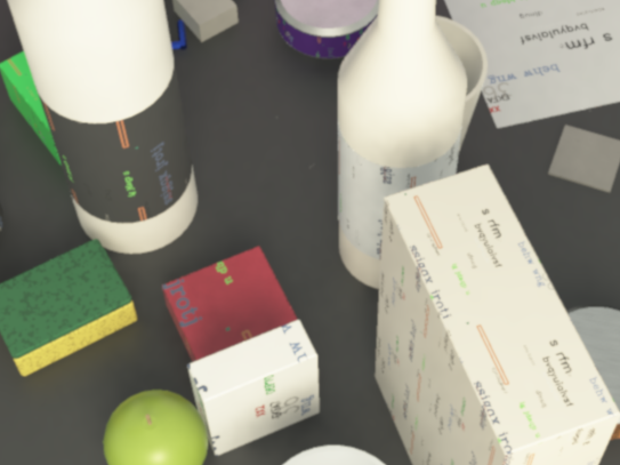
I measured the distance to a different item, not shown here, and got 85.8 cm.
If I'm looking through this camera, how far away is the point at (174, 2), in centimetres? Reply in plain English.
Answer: Somewhere near 102.1 cm.
